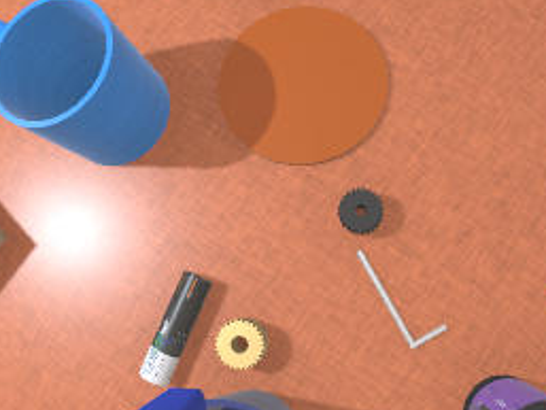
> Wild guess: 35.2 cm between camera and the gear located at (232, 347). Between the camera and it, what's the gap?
Roughly 32.6 cm
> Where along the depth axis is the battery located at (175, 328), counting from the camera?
Roughly 33 cm
